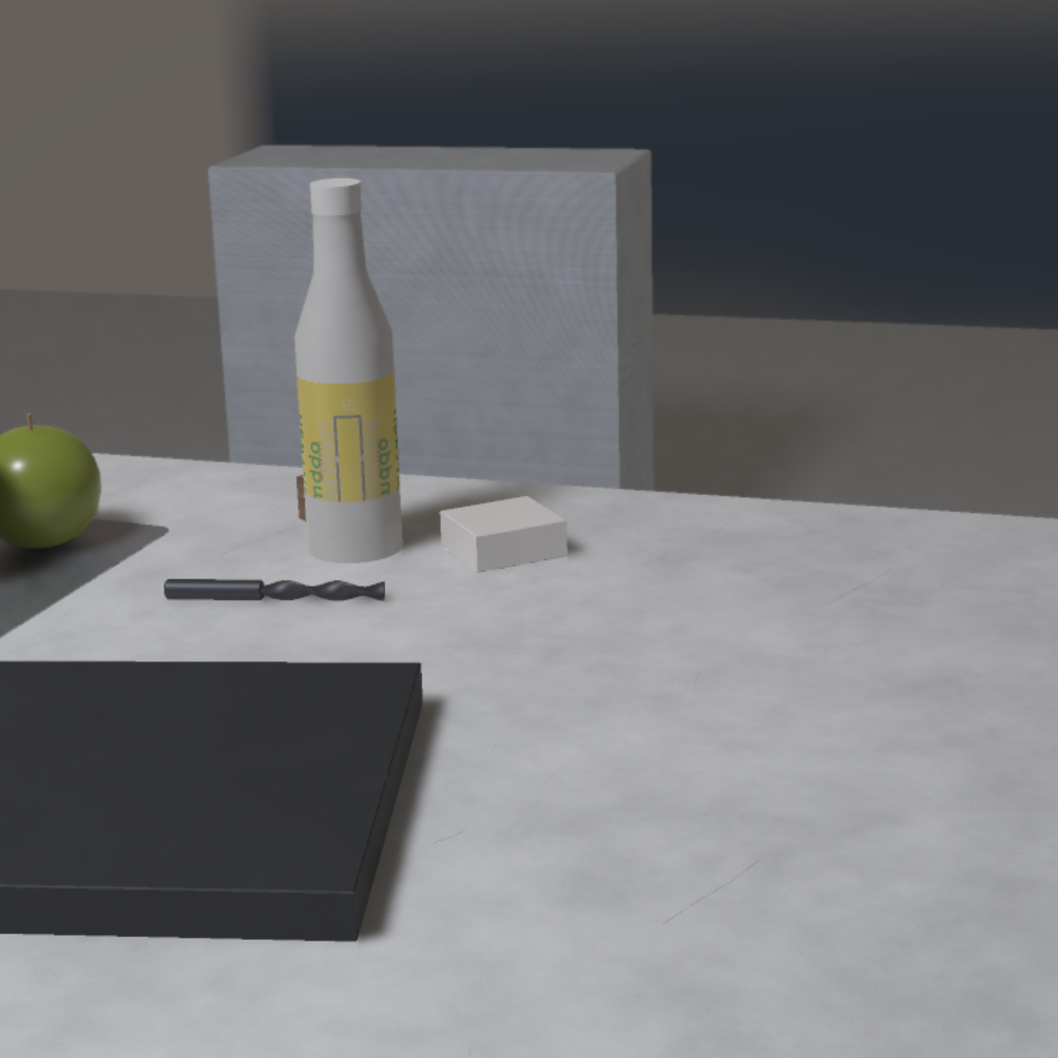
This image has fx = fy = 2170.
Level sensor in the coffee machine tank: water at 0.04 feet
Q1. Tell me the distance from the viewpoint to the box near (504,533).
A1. 4.3 feet

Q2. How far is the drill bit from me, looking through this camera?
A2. 4.2 feet

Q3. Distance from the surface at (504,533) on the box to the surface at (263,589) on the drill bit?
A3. 0.5 feet

